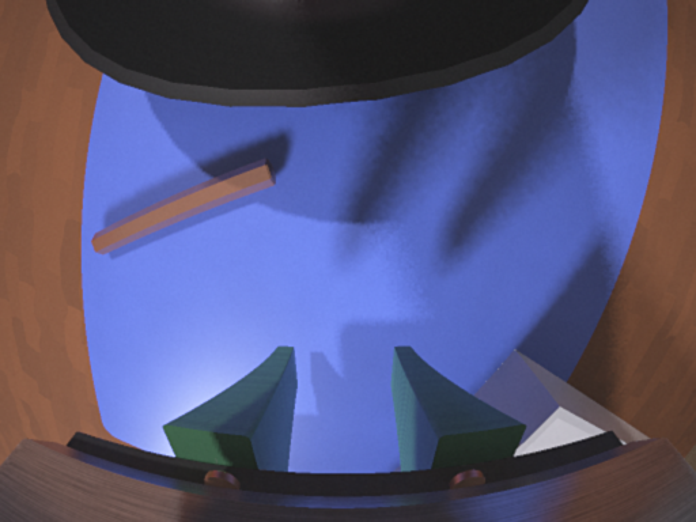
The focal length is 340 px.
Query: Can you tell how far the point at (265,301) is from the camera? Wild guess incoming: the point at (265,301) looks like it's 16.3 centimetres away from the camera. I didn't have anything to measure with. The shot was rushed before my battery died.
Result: Around 10.5 centimetres
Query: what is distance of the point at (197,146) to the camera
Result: Around 9 centimetres
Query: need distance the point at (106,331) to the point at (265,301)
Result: Around 7.1 centimetres
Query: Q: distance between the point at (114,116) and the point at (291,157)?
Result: Around 6.3 centimetres
